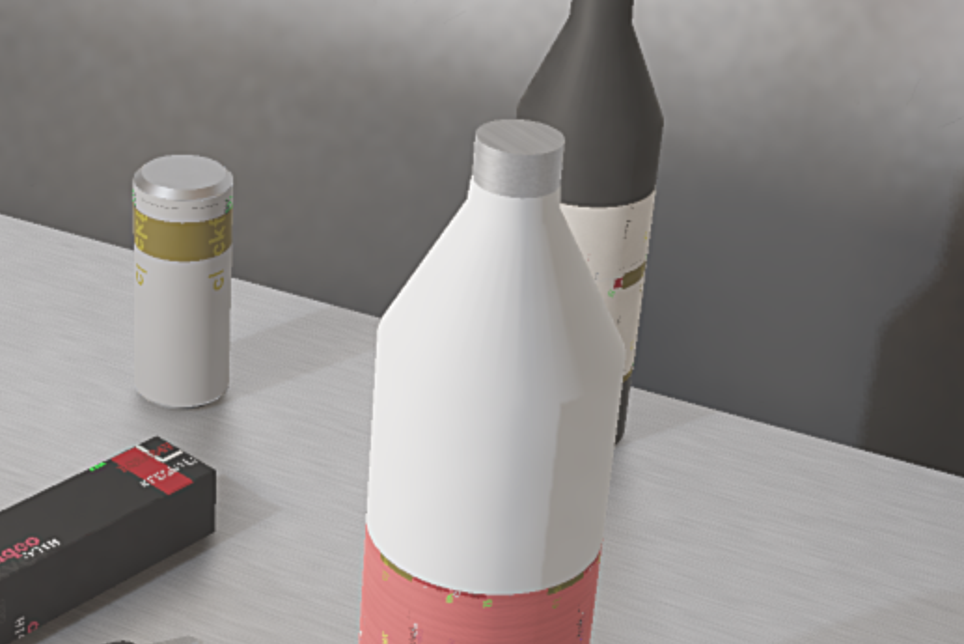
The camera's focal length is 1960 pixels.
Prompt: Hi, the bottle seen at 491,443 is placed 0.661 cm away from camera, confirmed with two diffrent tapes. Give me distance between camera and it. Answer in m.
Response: That 0.661 cm doesn't fit this picture. I'd estimate 0.661 m.

